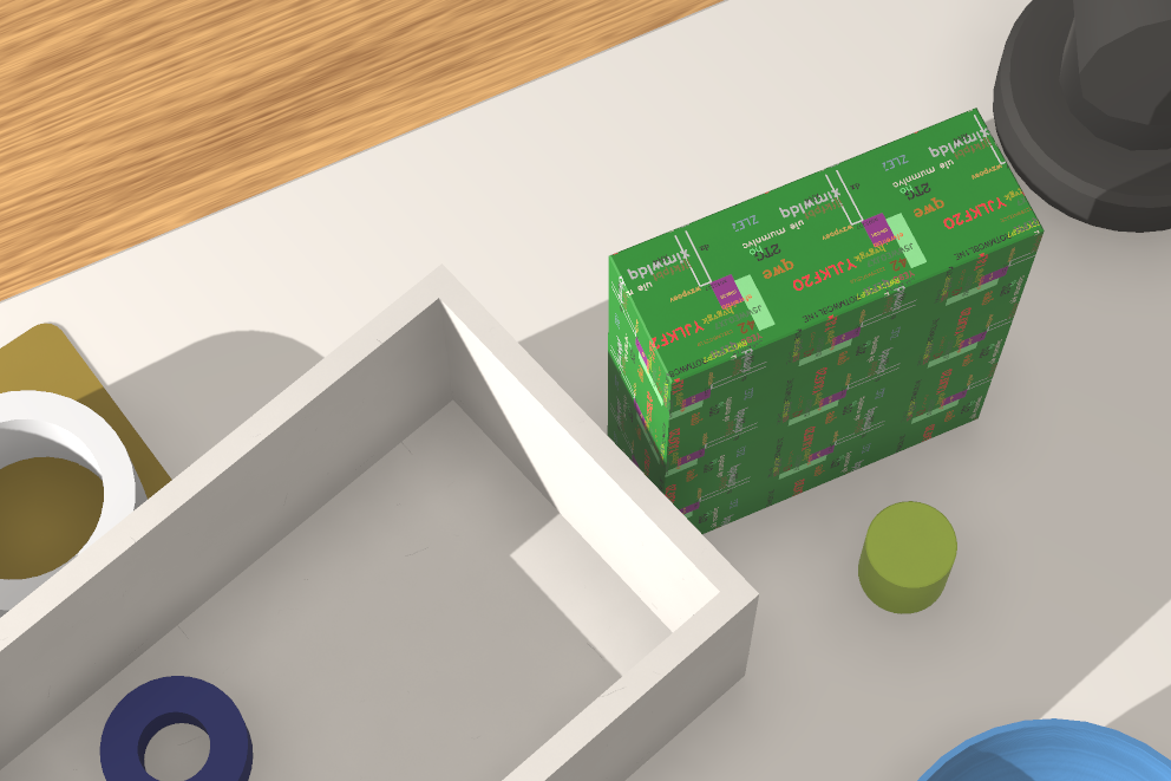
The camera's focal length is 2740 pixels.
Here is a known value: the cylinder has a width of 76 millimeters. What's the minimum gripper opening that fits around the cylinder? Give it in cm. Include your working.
Real size = 7.6 cm (your figure)
No estimate is needed, so the answer is 7.6 cm.
